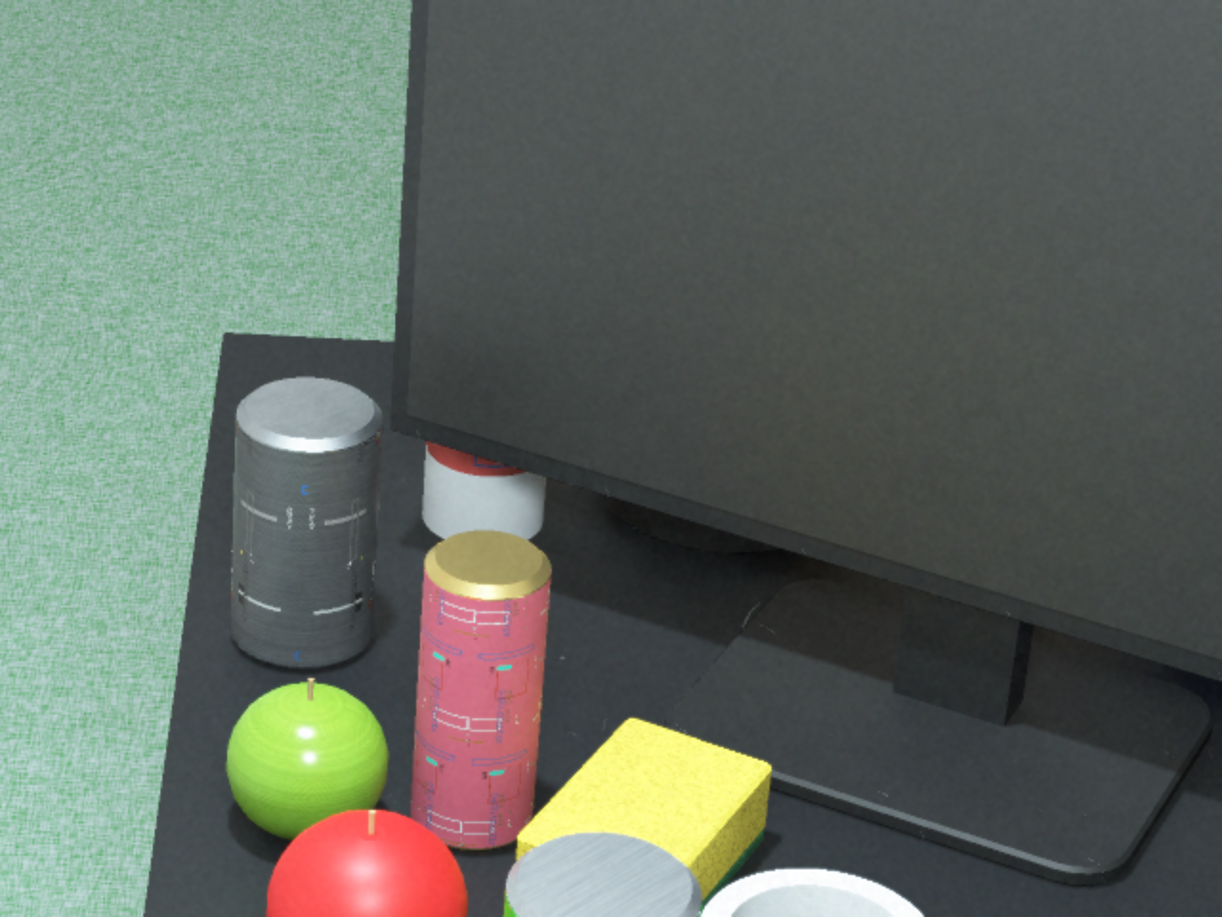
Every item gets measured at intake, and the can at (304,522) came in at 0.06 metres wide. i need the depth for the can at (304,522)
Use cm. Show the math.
True size ≈ 6.0 cm, as given
Edges: (233, 522), (376, 526)
Size in pixels = sqrt((376 - 233)^2 + (526 - 522)^2) = 143 px
Focal length ≈ 3730 px
Distance from the camera = focal length * true size / size in pixels = 3730 * 6.0 / 143 = 156.5 cm
